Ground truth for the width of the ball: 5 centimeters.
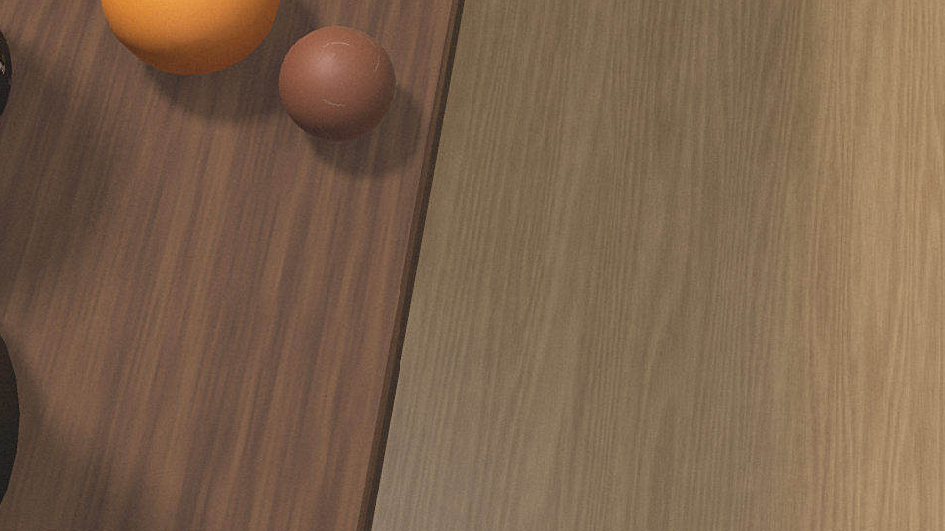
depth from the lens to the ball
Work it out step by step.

Real size = 5.0 cm (as stated)
Edges: (279, 83), (395, 83)
Size in pixels = 395 - 279 = 116 px
Focal length ≈ 1380 px
Distance = focal length · real size / size in pixels = 1380 · 5.0 / 116 = 59.5 cm
